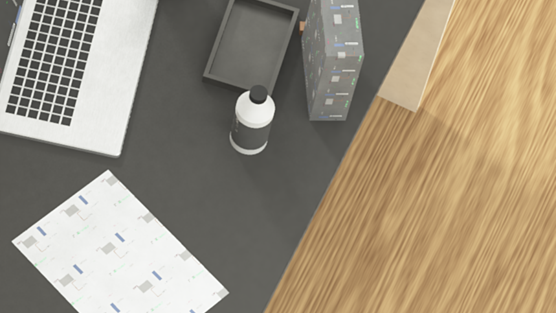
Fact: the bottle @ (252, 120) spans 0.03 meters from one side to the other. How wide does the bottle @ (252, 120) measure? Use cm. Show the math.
Real size ≈ 3.0 cm (from the question)
There's nothing to calculate: the width is 3.0 cm.
